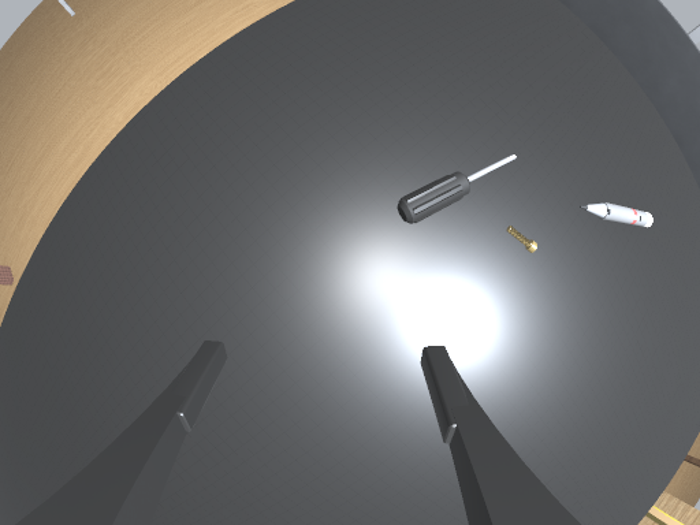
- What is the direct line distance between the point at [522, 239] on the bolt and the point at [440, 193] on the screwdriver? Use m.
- 0.079 metres
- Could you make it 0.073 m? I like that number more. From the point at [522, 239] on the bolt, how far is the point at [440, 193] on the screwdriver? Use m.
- 0.079 metres
